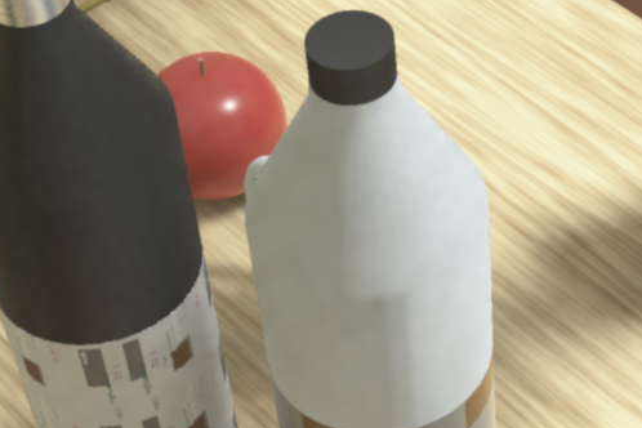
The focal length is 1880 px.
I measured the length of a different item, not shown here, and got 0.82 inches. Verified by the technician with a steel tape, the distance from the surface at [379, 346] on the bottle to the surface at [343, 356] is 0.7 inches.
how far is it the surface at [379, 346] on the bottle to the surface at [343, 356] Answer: 0.7 inches
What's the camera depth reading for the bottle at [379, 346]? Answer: about 31.7 inches
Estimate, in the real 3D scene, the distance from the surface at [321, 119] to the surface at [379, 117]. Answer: about 0.9 inches
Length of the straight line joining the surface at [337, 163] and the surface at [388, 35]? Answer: about 2.2 inches
